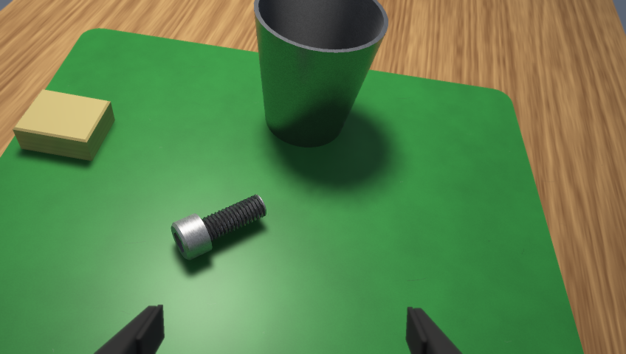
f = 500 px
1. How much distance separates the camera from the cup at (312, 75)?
The camera is 0.315 m from the cup at (312, 75).
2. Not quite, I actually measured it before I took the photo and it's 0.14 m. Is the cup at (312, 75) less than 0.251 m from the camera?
yes
